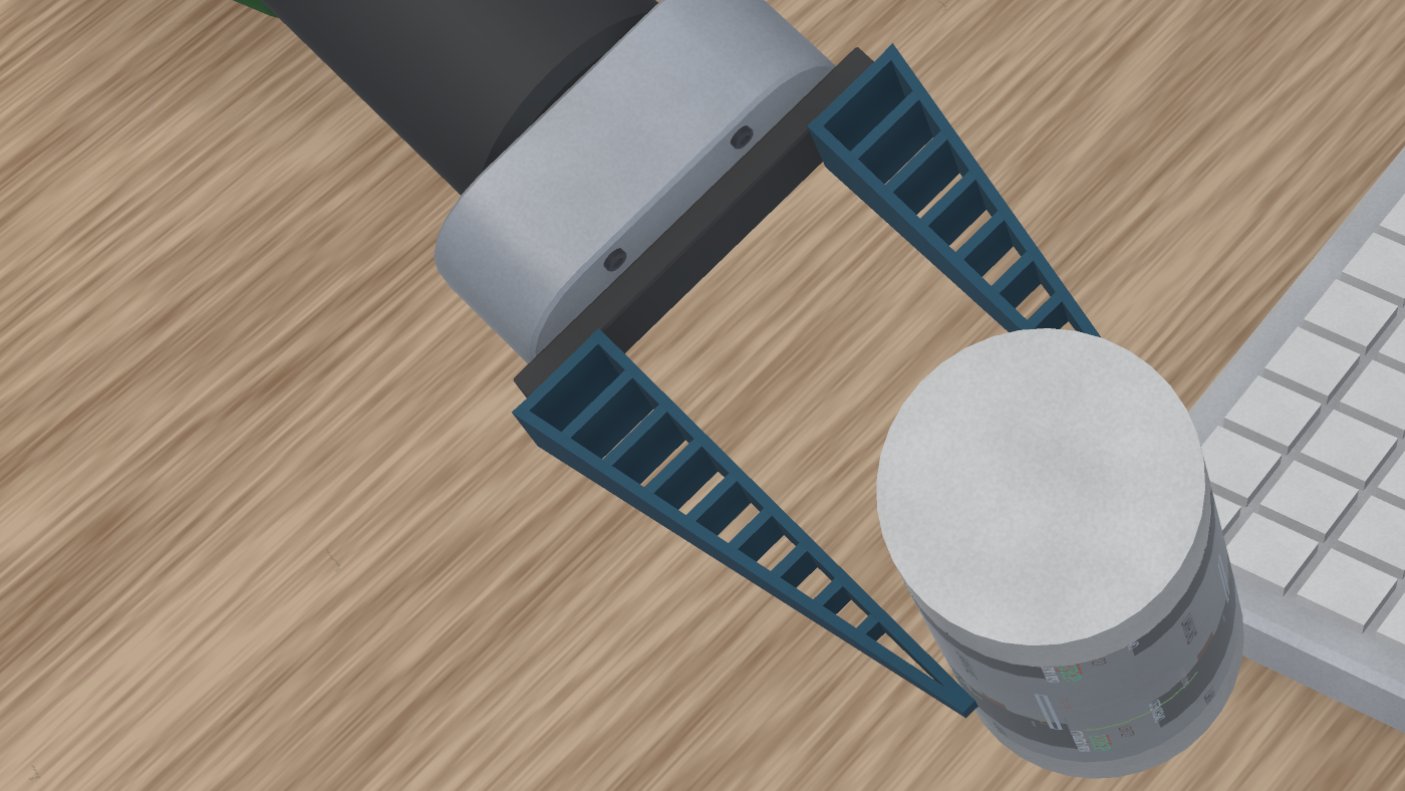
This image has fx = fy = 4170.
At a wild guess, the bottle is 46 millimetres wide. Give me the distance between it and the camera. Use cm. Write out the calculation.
True size ≈ 5.3 cm
Edges: (921, 614), (1212, 493)
Apparent size = sqrt((1212 - 921)^2 + (614 - 493)^2) = 315 px
Distance from the camera = focal length * true size / apparent size = 4170 * 5.3 / 315 = 70.2 cm
